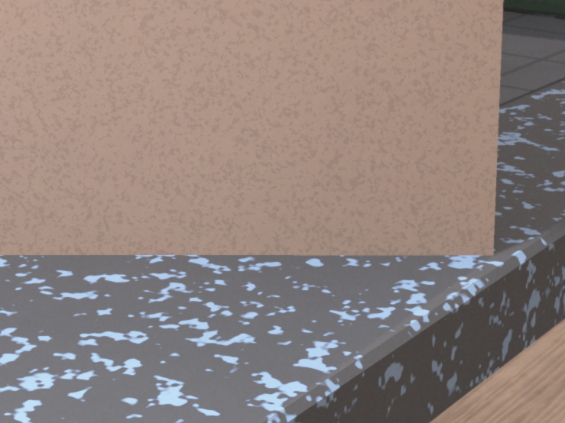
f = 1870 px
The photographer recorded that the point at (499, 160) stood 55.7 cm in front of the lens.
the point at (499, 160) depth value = 55.7 cm
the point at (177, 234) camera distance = 47.4 cm
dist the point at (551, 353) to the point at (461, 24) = 240.6 cm
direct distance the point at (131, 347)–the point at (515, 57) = 30 cm
